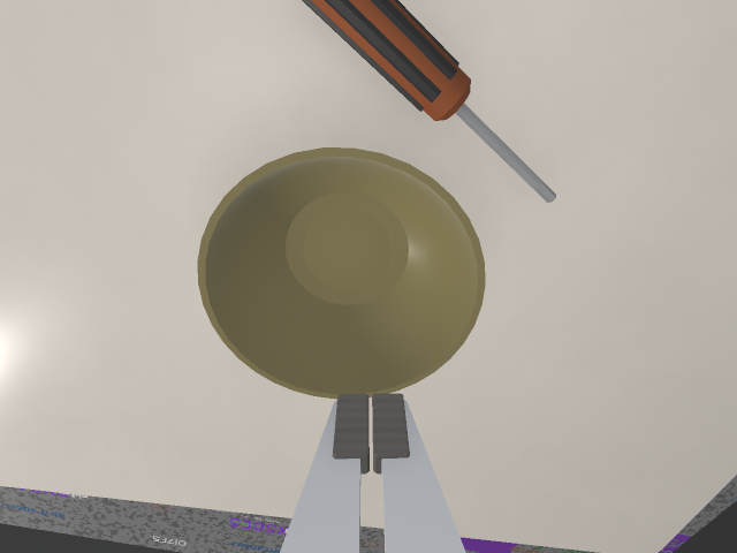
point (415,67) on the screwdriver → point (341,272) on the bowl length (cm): 10
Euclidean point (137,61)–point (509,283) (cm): 20.1
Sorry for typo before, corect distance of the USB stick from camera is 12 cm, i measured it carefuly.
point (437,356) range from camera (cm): 17.6
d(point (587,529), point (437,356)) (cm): 26.5
